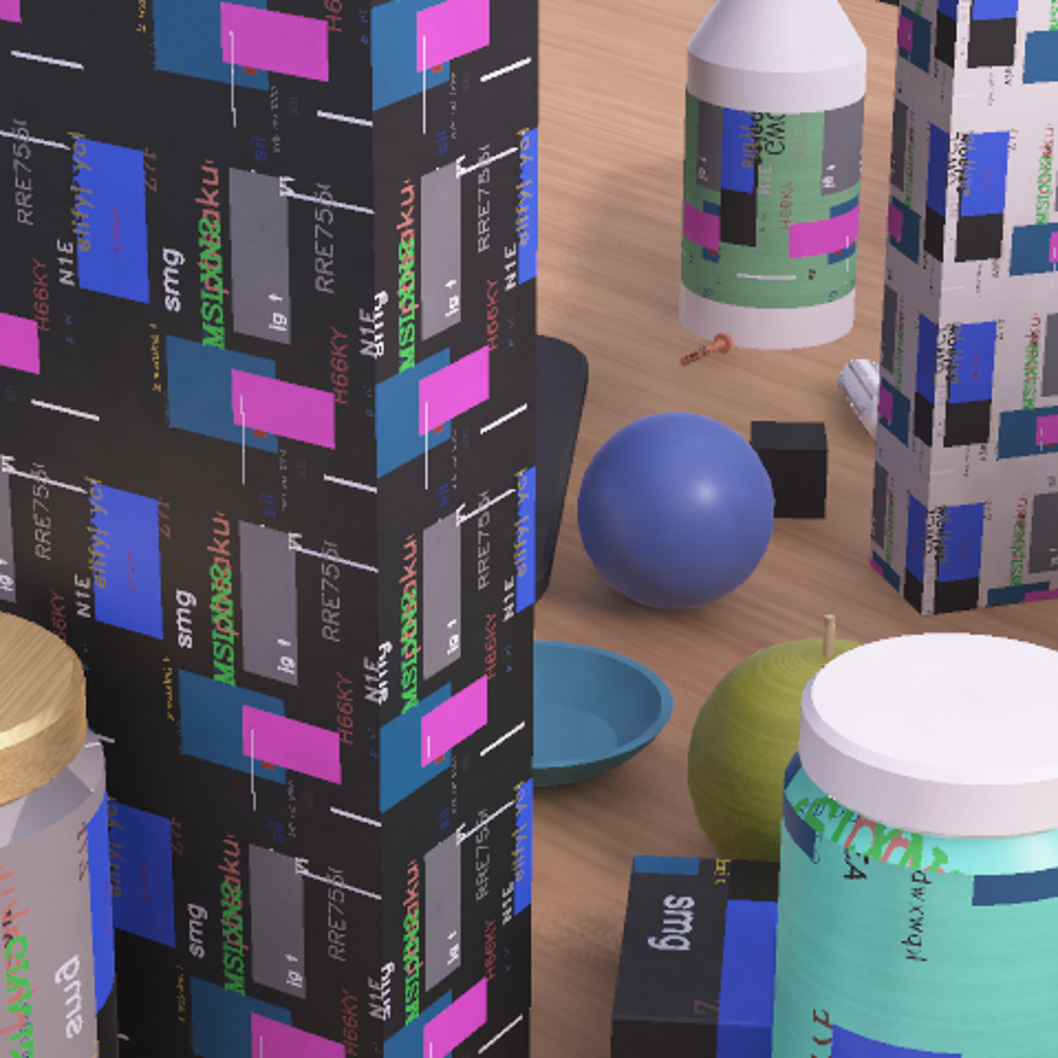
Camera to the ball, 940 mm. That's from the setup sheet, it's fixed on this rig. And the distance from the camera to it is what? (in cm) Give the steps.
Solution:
Distance from the camera ≈ 94.0 cm, as given
Answer: 94.0 cm
